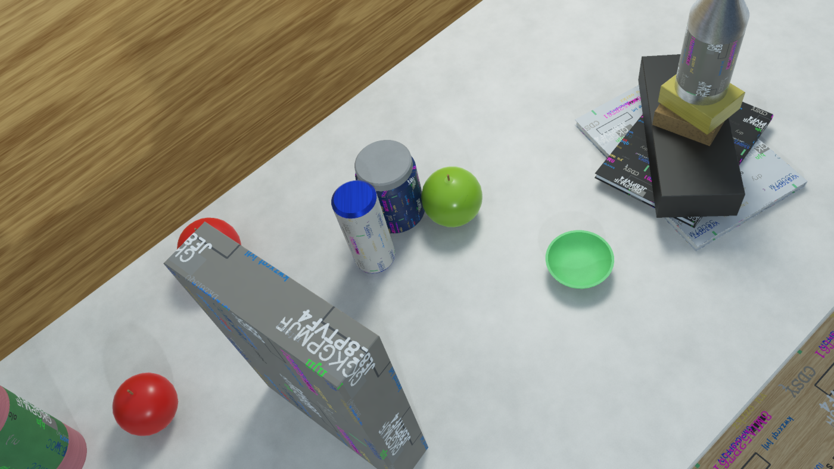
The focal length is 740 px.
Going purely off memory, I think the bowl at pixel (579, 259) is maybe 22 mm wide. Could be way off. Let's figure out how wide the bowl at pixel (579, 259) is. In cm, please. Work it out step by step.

Distance from the camera ≈ 88.7 cm
Opposite edges: (545, 259), (613, 259)
Size in pixels = 613 - 545 = 68 px
Actual size = distance from the camera * size in pixels / focal length = 88.7 * 68 / 740 = 8.2 cm
